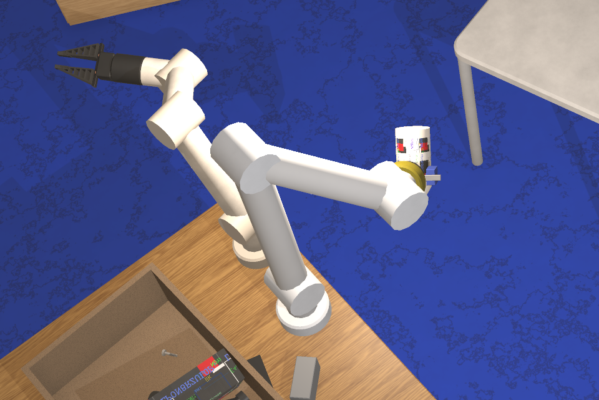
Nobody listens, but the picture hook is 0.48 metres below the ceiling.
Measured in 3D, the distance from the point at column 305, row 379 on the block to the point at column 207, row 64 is 1.62 metres.
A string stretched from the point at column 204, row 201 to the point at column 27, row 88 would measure 0.73 metres.
